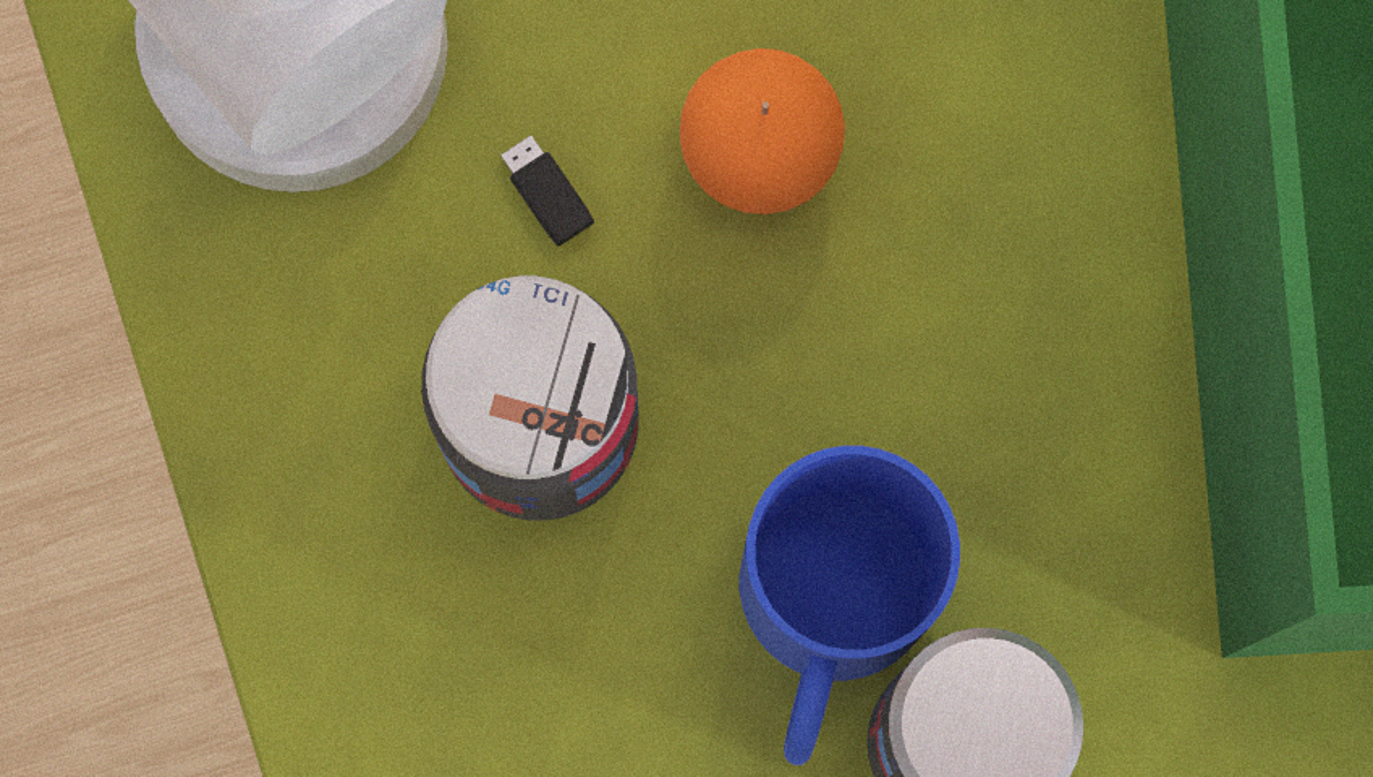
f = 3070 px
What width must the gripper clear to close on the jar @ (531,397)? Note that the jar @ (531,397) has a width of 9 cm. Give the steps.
Real size = 9.0 cm (from the question)
Answer: 9.0 cm
